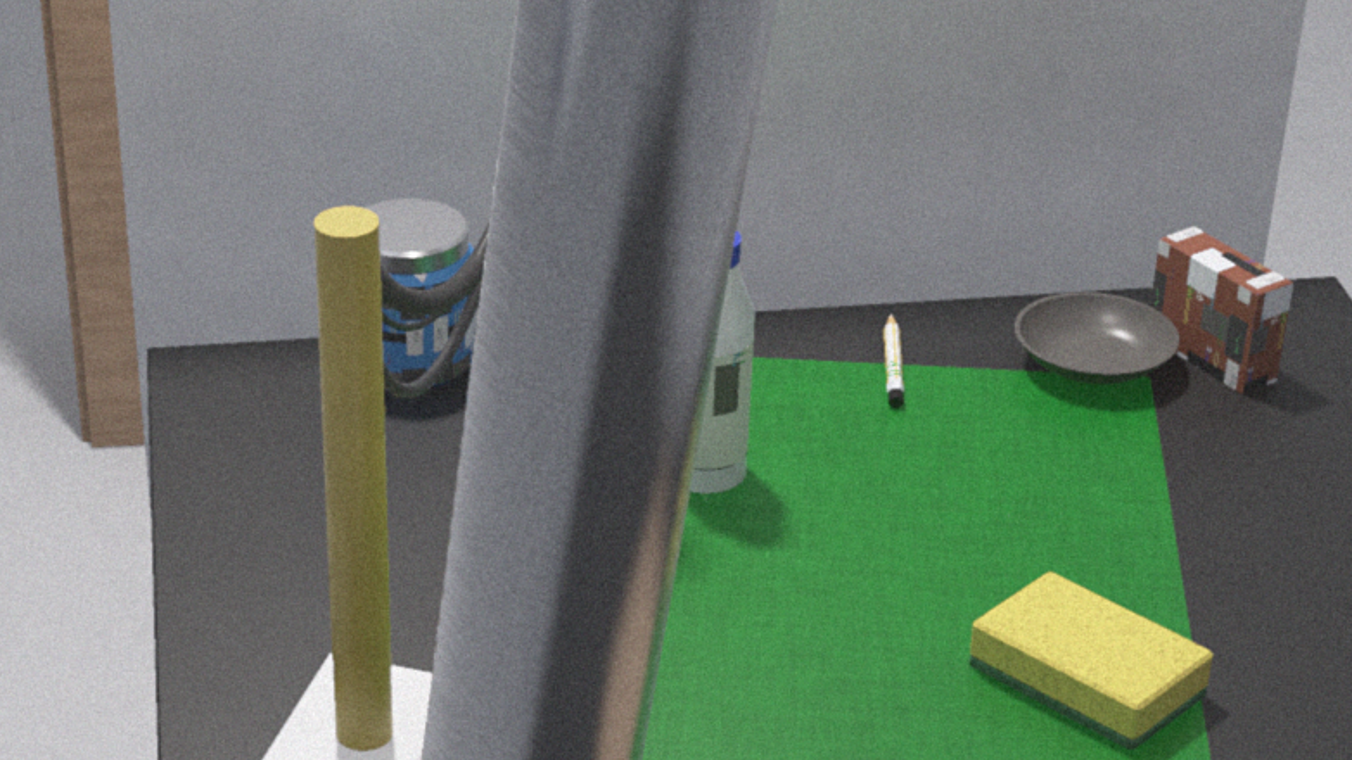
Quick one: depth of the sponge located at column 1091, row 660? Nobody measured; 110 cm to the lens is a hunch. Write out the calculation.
True size ≈ 10.9 cm
Opposite edges: (991, 611), (1187, 709)
Apparent size = √((1187 − 991)² + (709 − 611)²) = 219 px
Focal length ≈ 2910 px
Depth = focal length × true size / apparent size = 2910 × 10.9 / 219 = 144.8 cm
